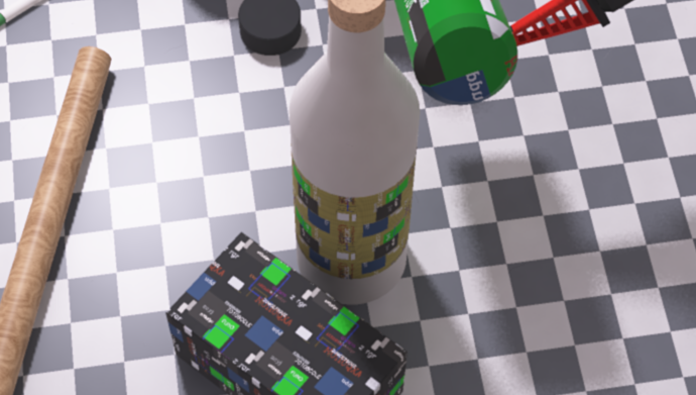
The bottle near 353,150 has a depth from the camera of 32.6 in.
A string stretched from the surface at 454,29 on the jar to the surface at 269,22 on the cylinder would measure 10.1 in.
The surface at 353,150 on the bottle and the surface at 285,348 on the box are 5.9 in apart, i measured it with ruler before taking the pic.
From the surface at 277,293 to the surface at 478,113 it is 9.3 in.
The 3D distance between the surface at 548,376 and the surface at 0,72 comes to 17.9 in.
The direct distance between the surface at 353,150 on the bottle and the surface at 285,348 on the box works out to 5.9 in.
